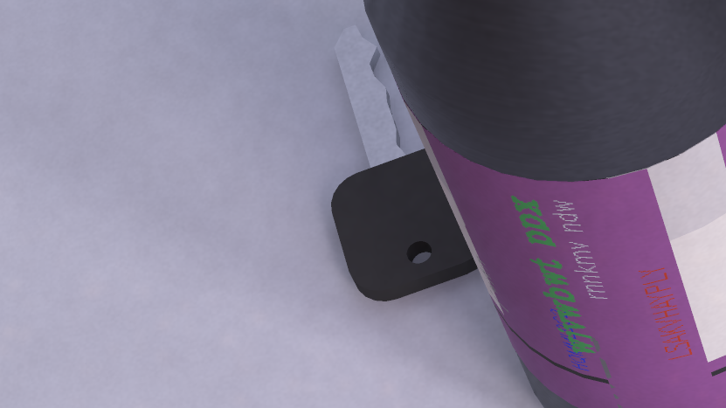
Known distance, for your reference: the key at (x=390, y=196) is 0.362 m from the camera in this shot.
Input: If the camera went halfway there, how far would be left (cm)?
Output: 18.1 centimetres
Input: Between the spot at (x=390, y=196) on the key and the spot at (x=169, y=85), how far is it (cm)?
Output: 4.4 centimetres
